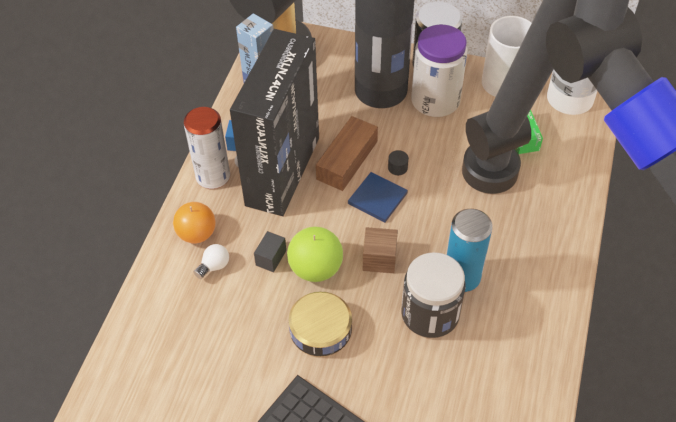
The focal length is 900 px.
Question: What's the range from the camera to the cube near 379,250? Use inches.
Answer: That's 49.4 in.

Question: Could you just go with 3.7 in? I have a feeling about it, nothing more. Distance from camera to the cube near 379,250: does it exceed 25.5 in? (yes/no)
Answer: yes

